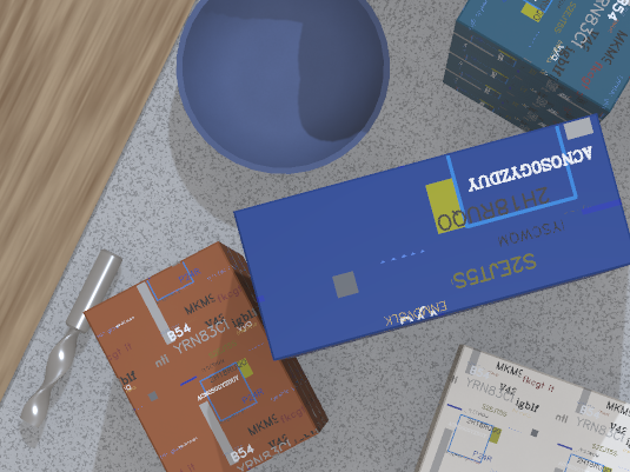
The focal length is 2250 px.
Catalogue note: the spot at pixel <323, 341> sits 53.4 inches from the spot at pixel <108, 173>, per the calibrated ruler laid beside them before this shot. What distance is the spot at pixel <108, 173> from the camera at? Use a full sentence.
The camera is separated from the spot at pixel <108, 173> by 100.4 inches.

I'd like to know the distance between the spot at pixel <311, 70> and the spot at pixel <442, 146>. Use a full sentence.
Going straight from the spot at pixel <311, 70> to the spot at pixel <442, 146> covers 4.1 inches.

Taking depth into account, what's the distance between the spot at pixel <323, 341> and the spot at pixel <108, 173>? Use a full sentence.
From the spot at pixel <323, 341> to the spot at pixel <108, 173> it is 53.4 inches.

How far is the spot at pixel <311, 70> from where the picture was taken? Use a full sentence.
The camera is separated from the spot at pixel <311, 70> by 60.4 inches.

